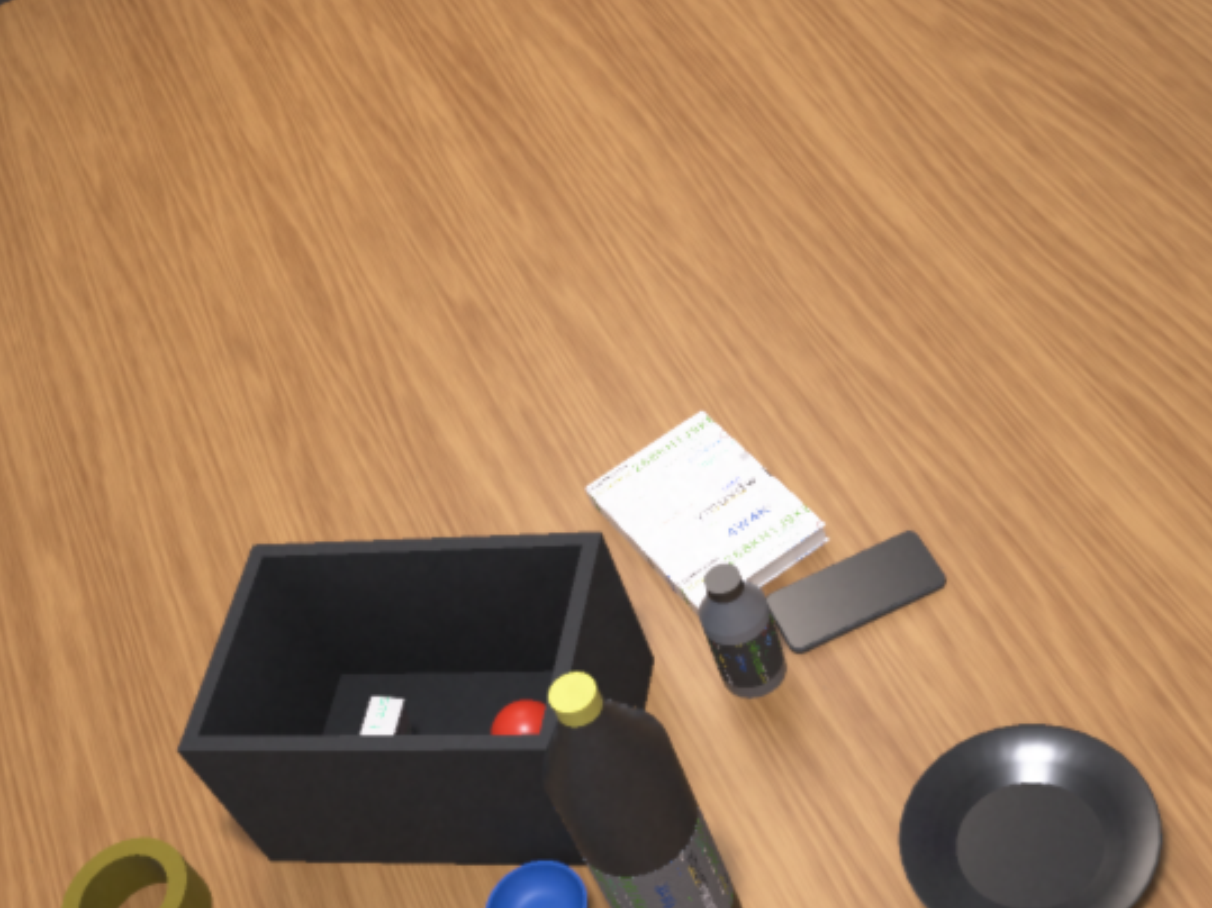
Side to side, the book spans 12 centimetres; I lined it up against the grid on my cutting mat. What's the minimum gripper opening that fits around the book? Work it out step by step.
Actual span = 12.0 cm (given)
Answer: 12.0 cm
